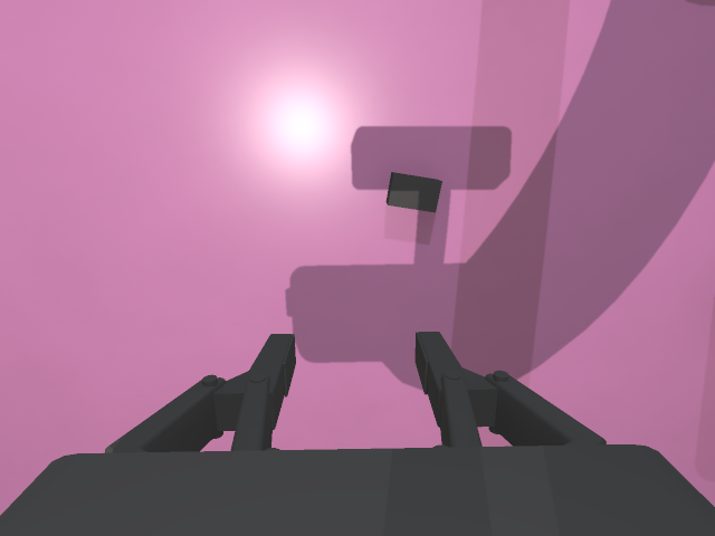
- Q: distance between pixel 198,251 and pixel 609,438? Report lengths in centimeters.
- 37.5 cm
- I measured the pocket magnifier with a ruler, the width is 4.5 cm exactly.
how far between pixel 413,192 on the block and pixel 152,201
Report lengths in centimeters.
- 18.2 cm
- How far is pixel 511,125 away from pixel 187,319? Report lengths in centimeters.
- 27.4 cm
